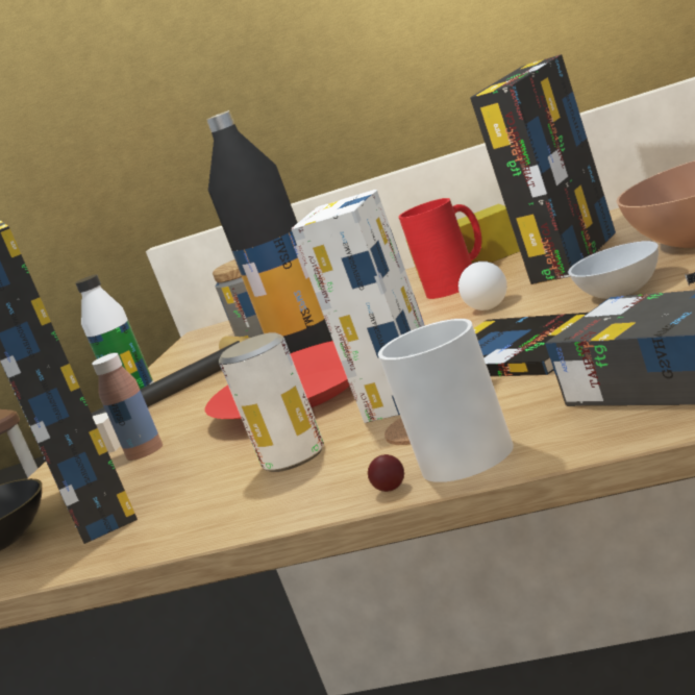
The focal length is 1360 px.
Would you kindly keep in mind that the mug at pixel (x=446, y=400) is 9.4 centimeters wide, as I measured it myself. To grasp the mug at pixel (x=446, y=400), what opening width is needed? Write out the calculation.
Actual size = 9.4 cm (your figure)
No estimate is needed, so the answer is 9.4 cm.
